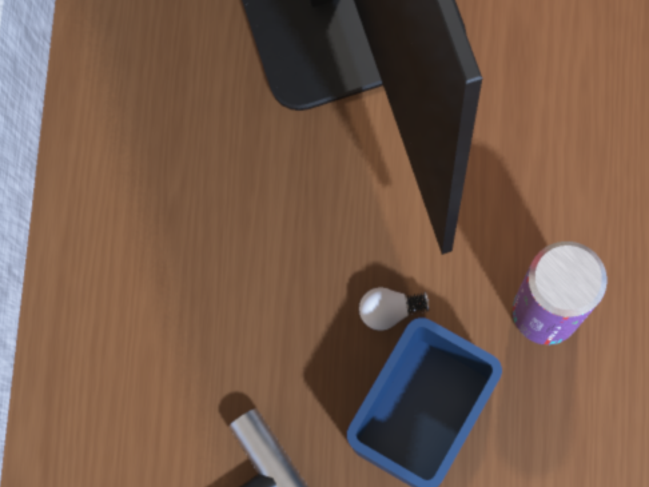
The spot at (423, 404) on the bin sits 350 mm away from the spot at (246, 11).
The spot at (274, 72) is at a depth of 976 mm.
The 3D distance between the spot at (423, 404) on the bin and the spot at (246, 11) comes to 350 mm.
